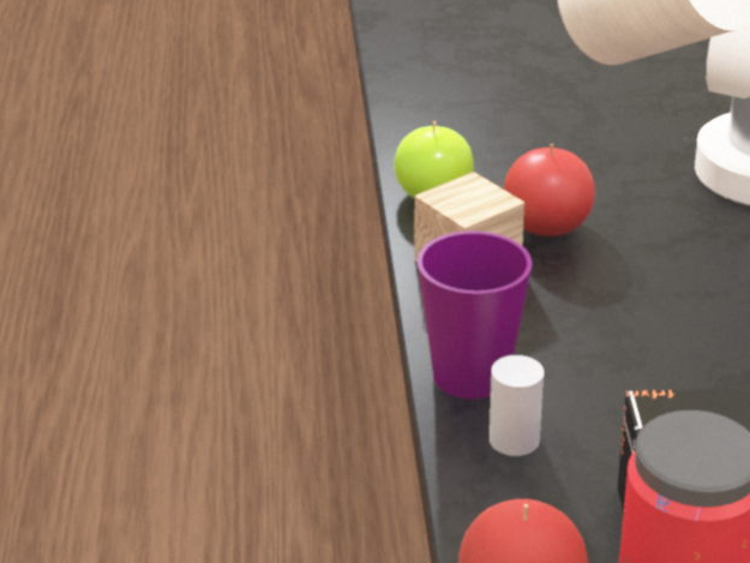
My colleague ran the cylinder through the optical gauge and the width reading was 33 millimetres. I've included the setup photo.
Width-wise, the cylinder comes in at 33 millimetres.
